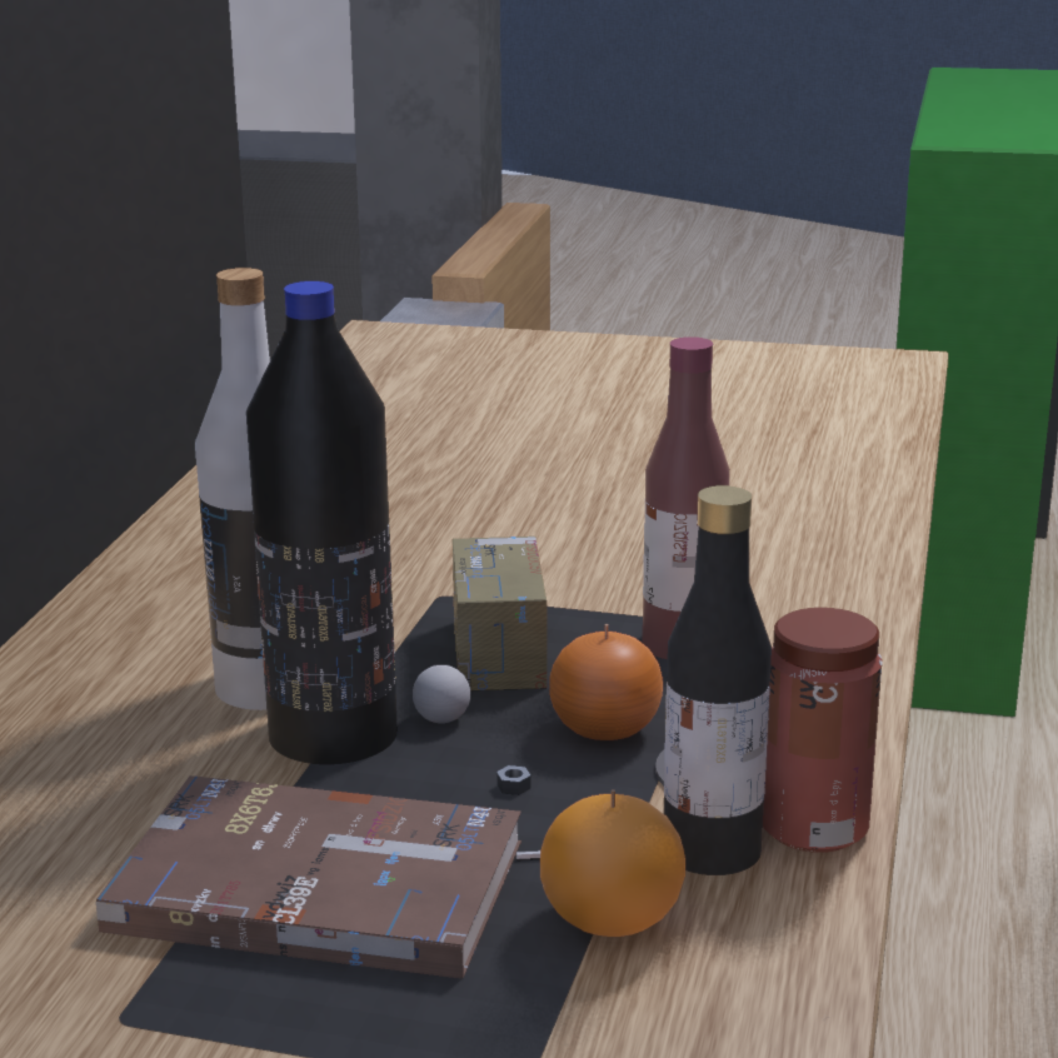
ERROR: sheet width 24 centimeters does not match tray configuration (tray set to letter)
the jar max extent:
15 centimeters
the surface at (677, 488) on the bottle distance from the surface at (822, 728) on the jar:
28 centimeters
